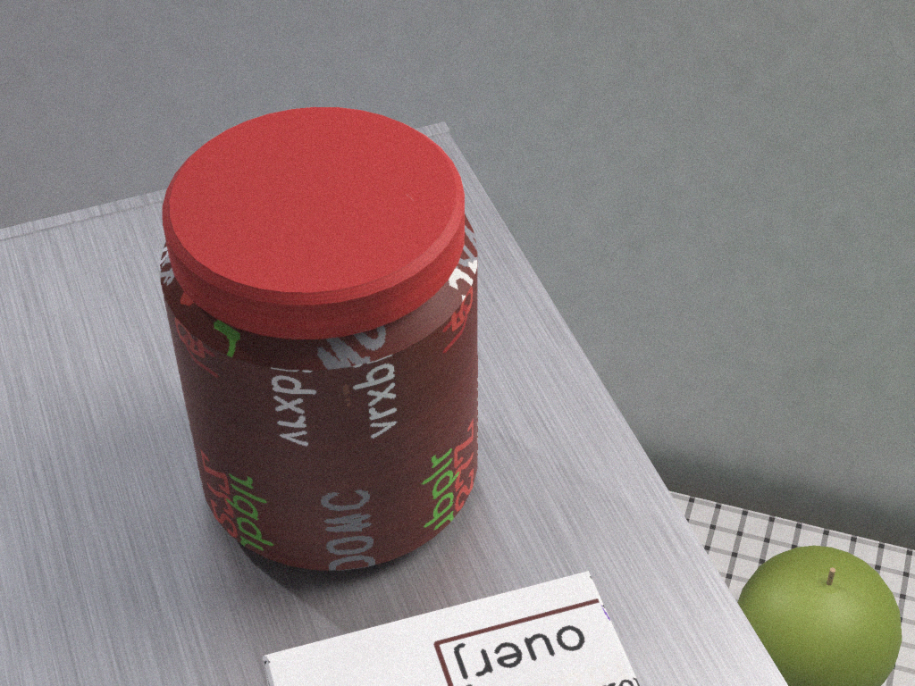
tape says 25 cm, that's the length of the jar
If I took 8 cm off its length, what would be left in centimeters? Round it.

17

